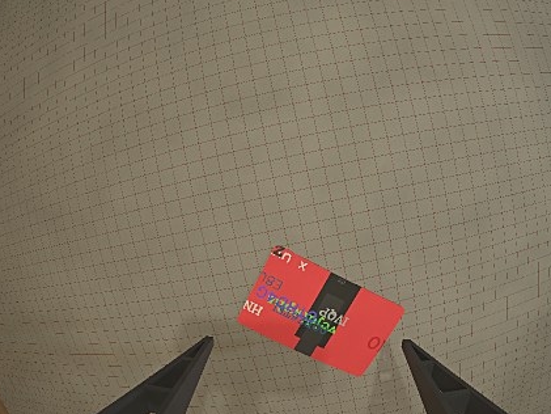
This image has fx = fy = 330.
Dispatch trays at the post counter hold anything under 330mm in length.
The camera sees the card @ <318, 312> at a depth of 179mm.
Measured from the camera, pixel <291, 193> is 176mm away.
